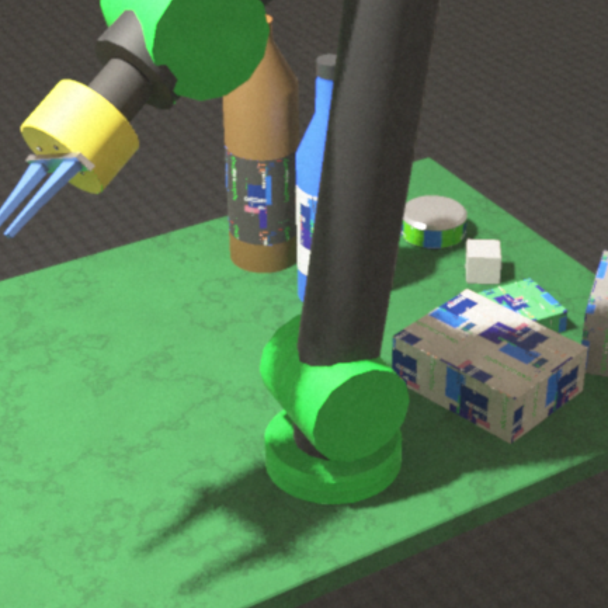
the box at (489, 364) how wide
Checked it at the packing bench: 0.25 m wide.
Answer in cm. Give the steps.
Actual span ≈ 25.0 cm (from the question)
Answer: 25.0 cm
